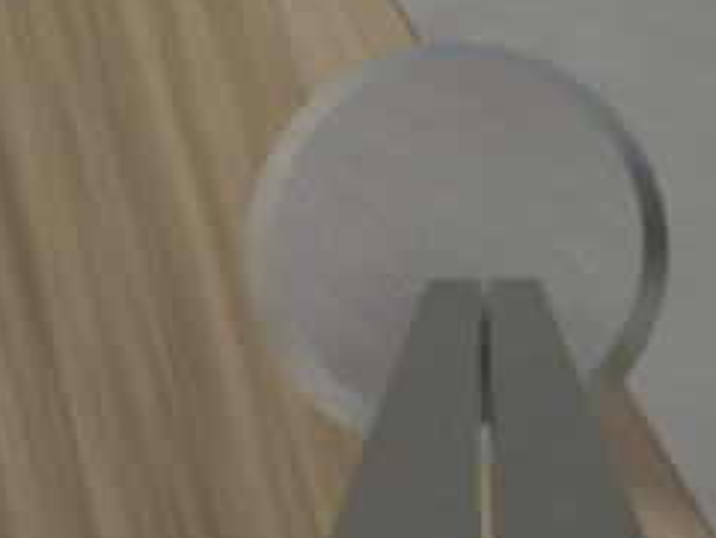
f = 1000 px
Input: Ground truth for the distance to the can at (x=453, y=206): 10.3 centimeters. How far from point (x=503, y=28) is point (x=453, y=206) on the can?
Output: Between point (x=453, y=206) on the can and point (x=503, y=28), the distance is 85.2 centimeters.
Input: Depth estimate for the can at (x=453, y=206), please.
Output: The can at (x=453, y=206) sits 10.3 centimeters from the camera.
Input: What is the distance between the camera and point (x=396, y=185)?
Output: The camera is separated from point (x=396, y=185) by 10.4 centimeters.
